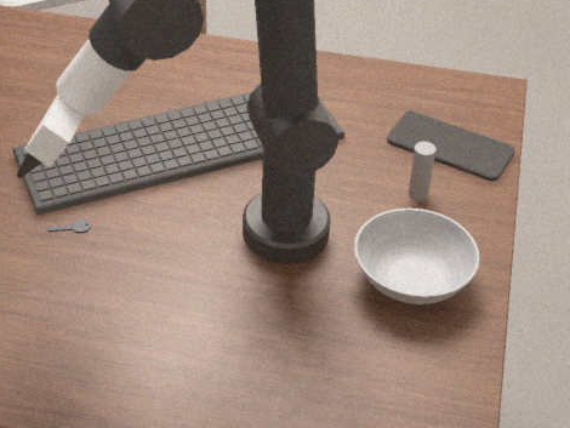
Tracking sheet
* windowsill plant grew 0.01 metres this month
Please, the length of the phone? around 0.16 metres
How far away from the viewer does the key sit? around 1.49 metres
